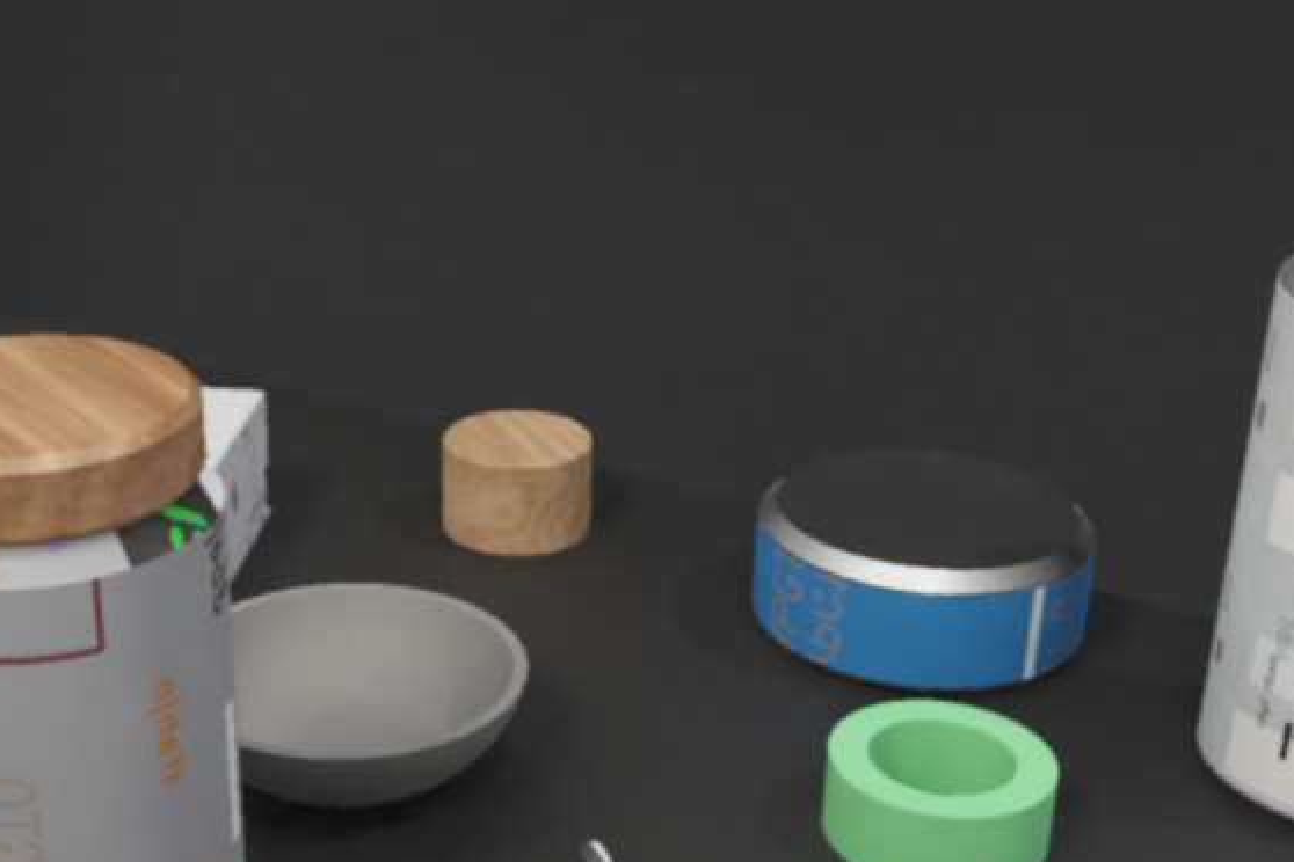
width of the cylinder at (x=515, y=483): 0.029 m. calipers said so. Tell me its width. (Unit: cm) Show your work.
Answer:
Actual size = 2.9 cm (as stated)
So the width is 2.9 cm.
